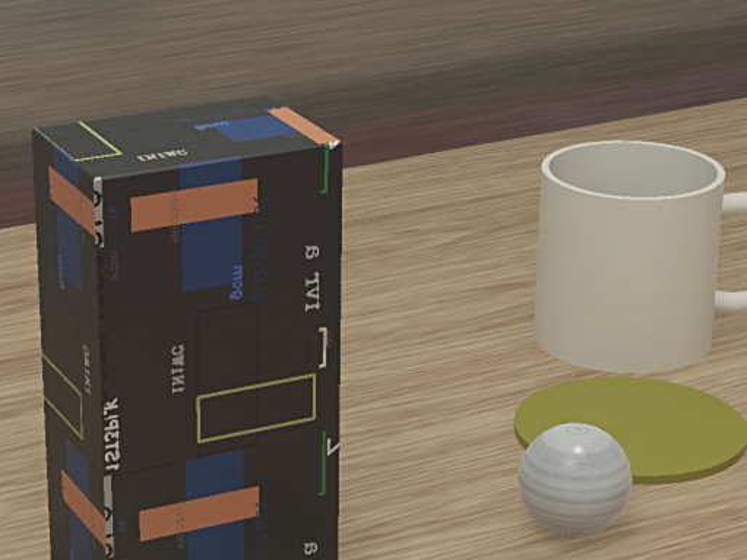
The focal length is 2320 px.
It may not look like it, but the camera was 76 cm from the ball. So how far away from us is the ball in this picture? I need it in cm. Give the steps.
Distance = 76.0 cm (from the question)
There's nothing to calculate: the depth is 76.0 cm.
